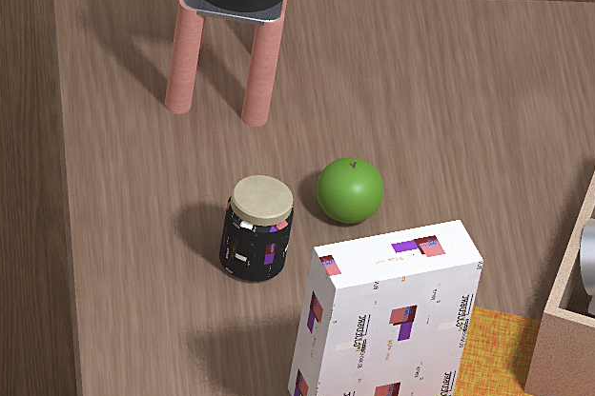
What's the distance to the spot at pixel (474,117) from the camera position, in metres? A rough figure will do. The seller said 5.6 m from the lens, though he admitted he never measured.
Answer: 4.4
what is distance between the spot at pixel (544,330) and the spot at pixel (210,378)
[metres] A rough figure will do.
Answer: 0.3
